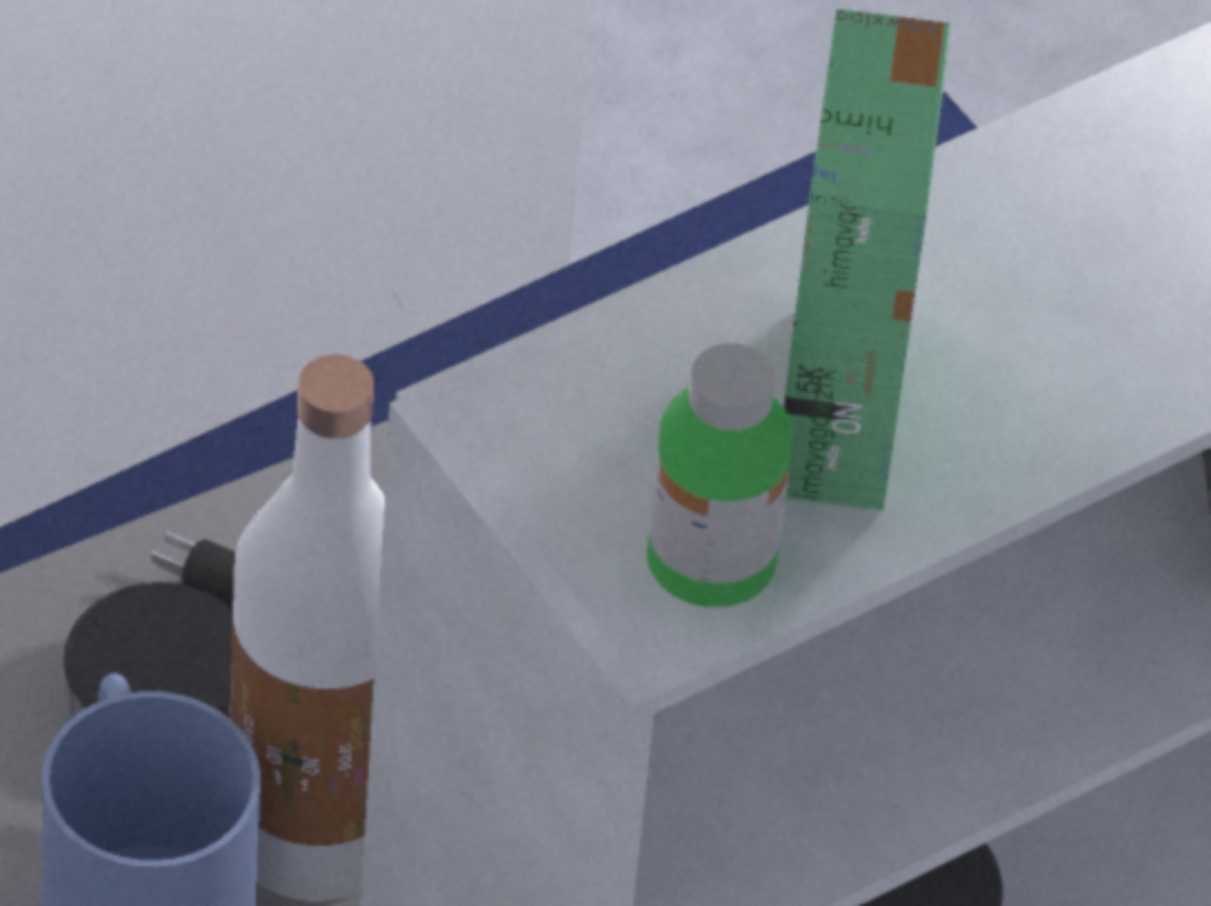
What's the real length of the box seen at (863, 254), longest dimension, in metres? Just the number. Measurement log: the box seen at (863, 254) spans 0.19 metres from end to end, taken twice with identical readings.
0.19
